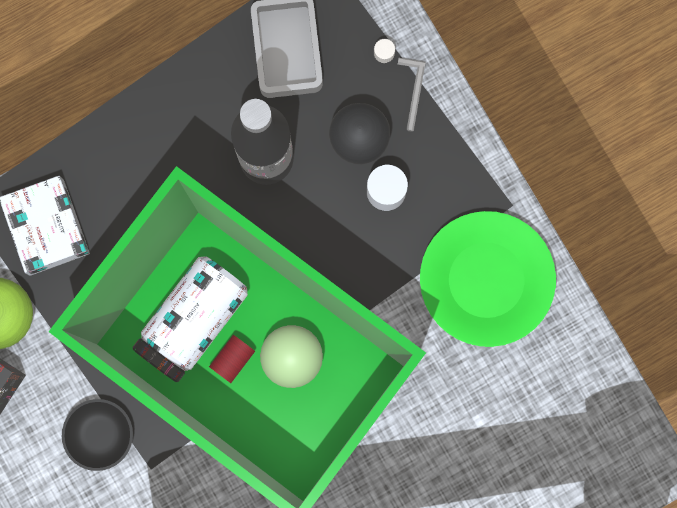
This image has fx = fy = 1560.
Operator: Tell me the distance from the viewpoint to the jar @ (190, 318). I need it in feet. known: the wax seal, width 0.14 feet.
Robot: 5.4
